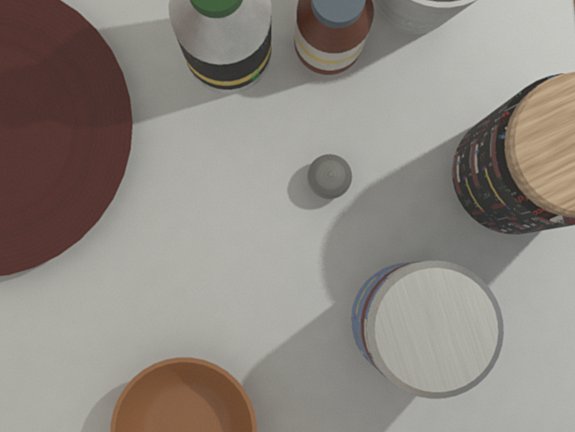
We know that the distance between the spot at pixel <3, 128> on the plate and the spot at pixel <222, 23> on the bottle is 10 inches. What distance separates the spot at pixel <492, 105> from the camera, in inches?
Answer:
31.6 inches
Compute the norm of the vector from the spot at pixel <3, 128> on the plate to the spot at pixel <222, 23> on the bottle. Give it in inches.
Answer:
10 inches
